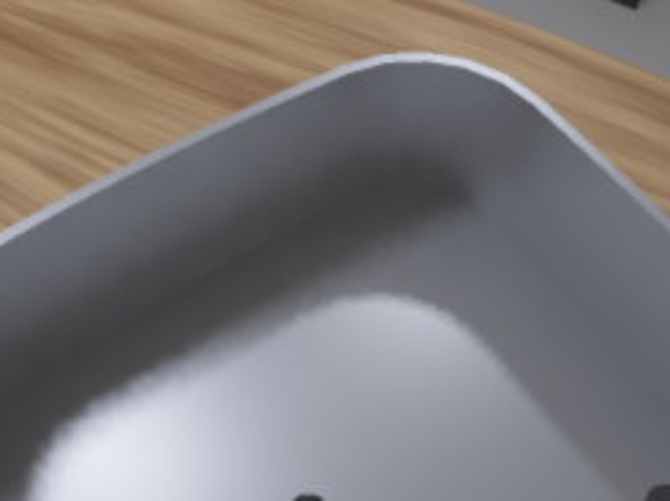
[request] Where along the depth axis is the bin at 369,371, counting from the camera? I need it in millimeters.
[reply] It's 212 mm away.
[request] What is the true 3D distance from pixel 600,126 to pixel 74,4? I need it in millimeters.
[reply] The distance is about 293 mm.
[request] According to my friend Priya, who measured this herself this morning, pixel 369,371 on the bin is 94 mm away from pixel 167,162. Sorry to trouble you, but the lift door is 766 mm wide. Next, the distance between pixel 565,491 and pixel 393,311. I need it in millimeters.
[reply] I get 85 mm.
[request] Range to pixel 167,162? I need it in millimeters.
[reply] 180 mm.
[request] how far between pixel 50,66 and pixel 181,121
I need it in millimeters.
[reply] Straight line: 91 mm.
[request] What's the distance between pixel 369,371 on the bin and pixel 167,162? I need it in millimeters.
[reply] Straight line: 94 mm.
